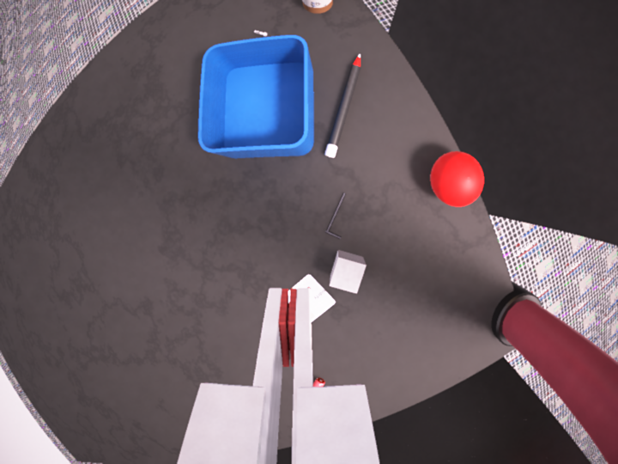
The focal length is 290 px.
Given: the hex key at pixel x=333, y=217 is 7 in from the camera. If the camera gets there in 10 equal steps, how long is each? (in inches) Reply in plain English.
That comes to 0.7 in.
